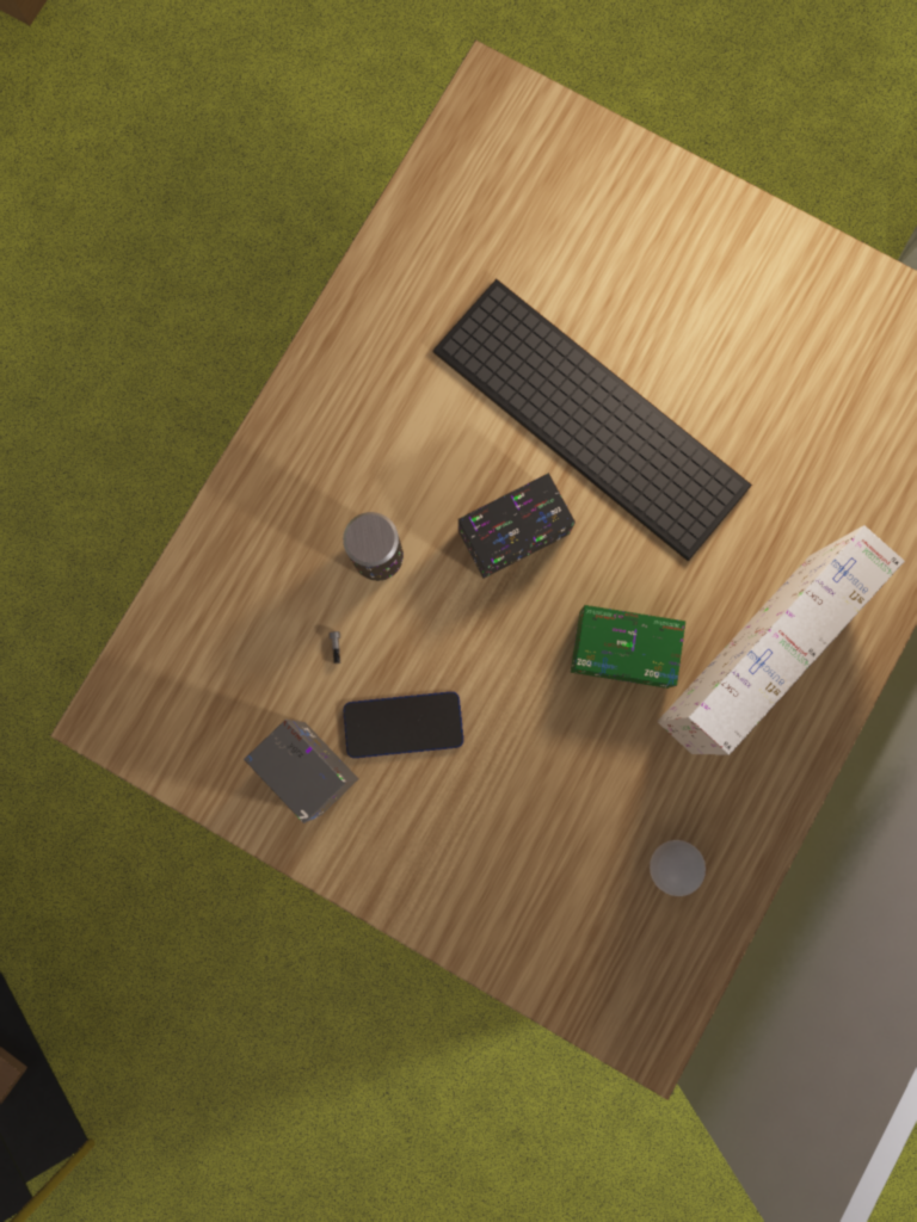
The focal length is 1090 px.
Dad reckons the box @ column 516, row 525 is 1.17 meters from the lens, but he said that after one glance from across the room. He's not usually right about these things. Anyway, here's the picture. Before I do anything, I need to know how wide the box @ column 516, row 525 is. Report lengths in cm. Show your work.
Distance from the camera ≈ 135.1 cm
Edges: (501, 496), (530, 553)
Apparent span = √((530 − 501)² + (553 − 496)²) = 64 px
Actual span = distance from the camera × apparent span ÷ focal length = 135.1 × 64 ÷ 1090 = 7.9 cm
